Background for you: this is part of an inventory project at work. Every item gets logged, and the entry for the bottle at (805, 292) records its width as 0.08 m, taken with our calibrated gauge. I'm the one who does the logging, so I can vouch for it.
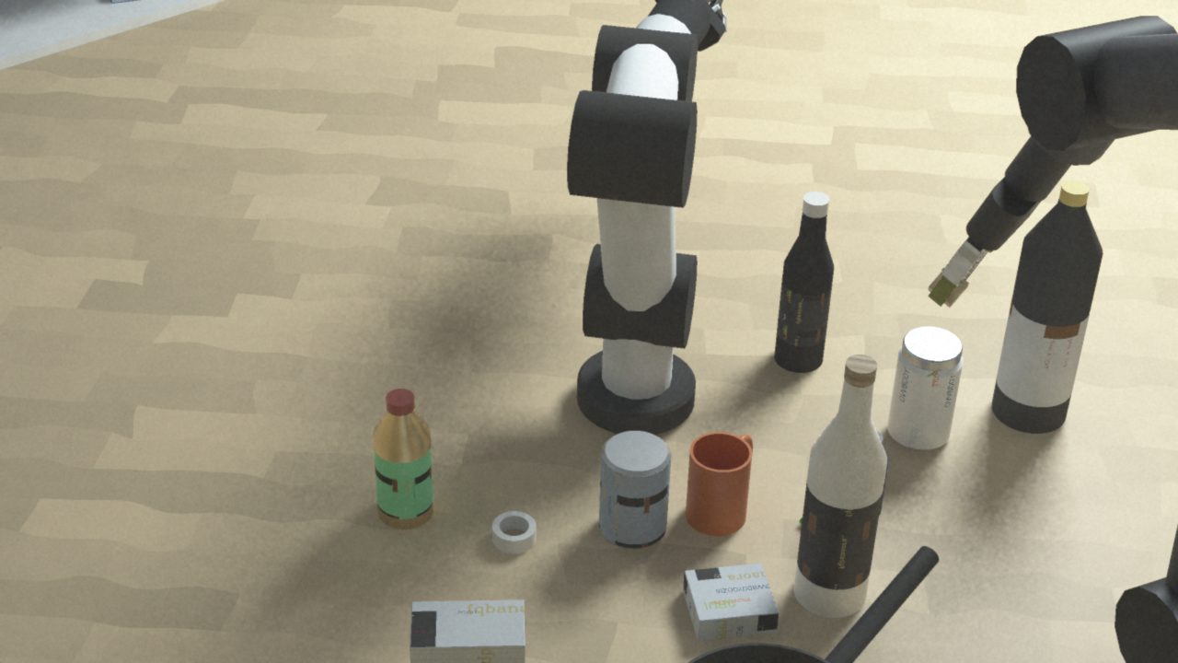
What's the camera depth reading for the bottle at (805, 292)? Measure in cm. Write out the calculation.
Actual size = 8.0 cm (given)
Edge pixels: (782, 279), (831, 285)
Size in pixels = sqrt((831 - 782)^2 + (285 - 279)^2) = 49 px
Focal length ≈ 1840 px
Depth = focal length * actual size / size in pixels = 1840 * 8.0 / 49 = 300.4 cm
